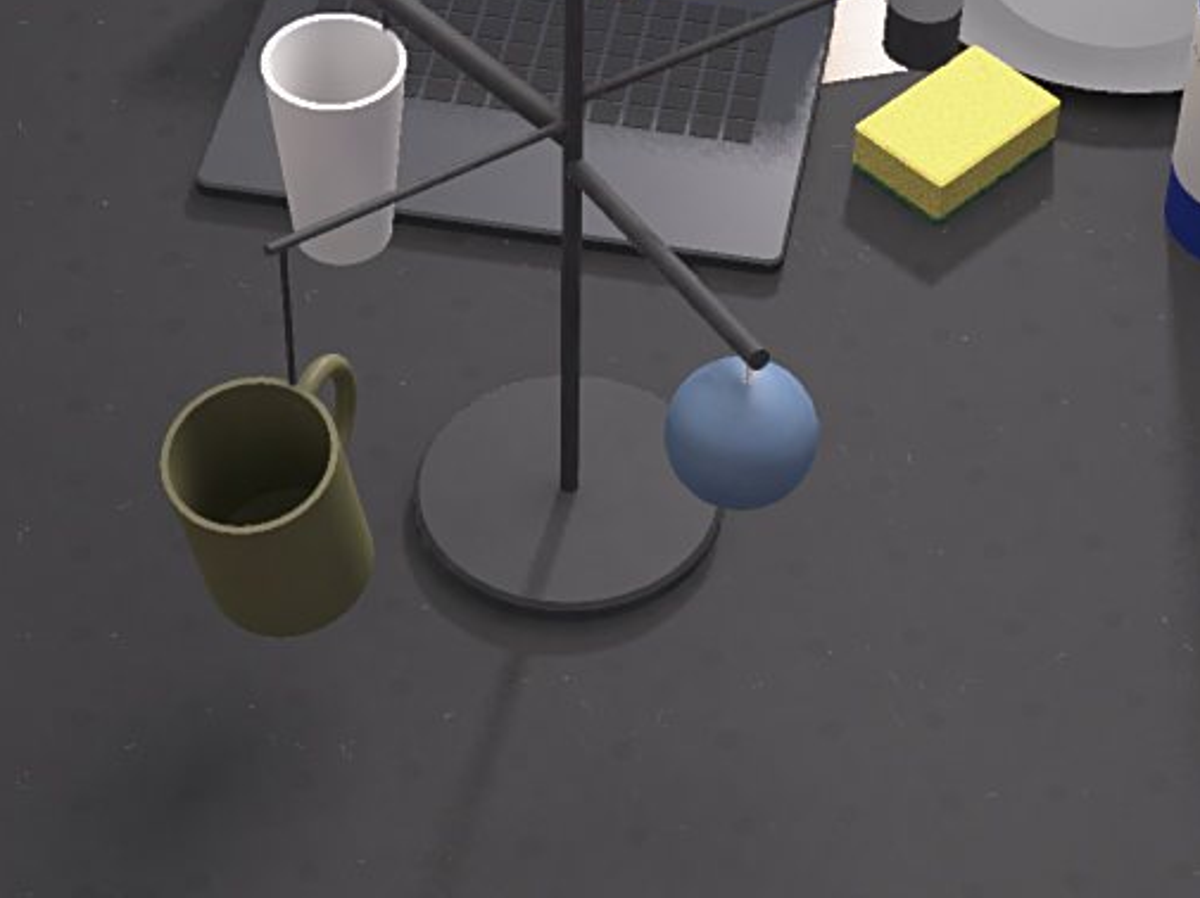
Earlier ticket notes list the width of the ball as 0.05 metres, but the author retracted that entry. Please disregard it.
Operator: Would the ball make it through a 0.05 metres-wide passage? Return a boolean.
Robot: False
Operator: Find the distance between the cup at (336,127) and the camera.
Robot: 1.57 metres.
